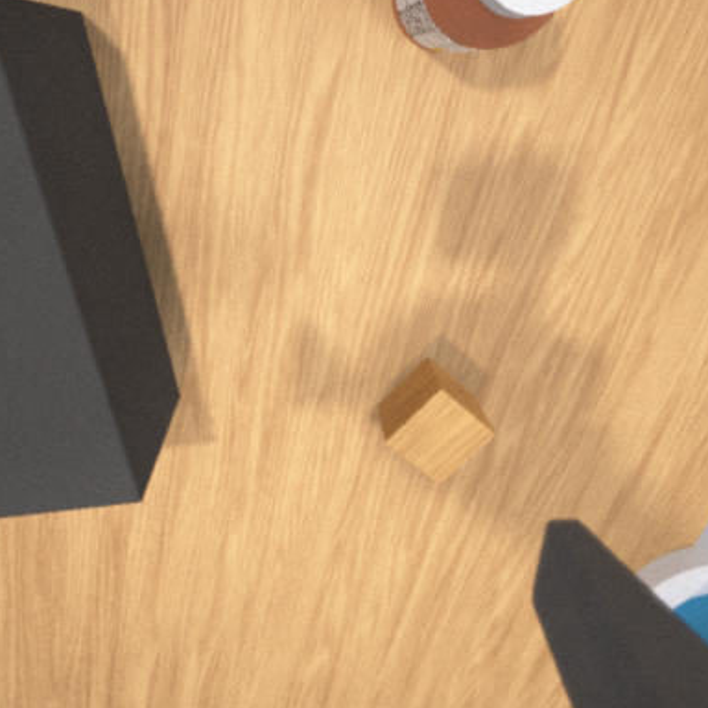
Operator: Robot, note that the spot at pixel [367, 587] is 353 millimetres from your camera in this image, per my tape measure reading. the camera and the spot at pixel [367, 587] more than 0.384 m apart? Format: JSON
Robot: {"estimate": false}
